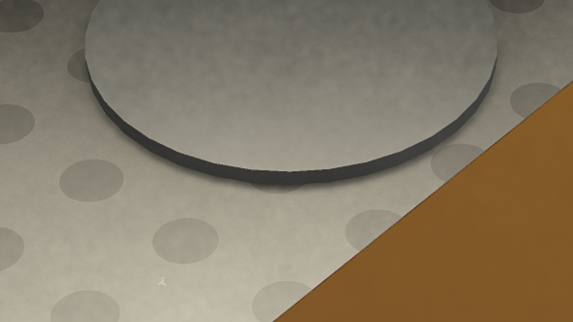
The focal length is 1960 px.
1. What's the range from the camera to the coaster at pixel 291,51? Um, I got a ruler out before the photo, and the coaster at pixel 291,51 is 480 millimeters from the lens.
480 millimeters
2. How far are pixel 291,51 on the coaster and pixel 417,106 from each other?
37 millimeters
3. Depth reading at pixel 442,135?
459 millimeters
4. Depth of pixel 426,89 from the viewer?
468 millimeters
